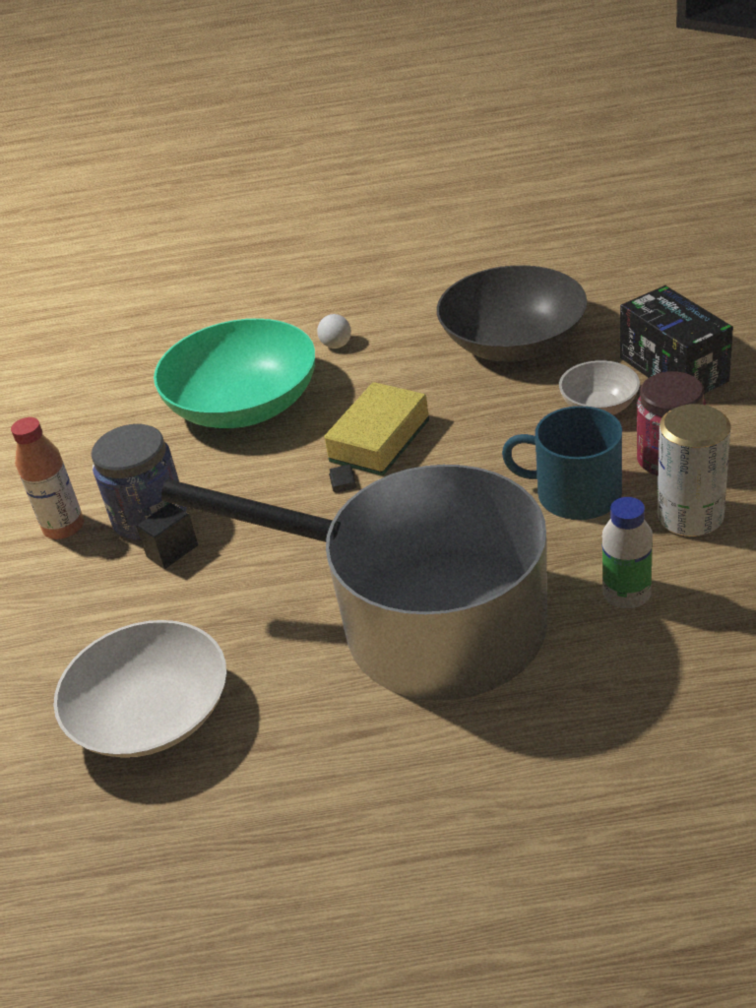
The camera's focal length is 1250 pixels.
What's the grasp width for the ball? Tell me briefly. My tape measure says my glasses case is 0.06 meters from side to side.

0.04 meters, roughly.

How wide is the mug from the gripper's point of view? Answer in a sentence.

That'd be about 0.12 meters.

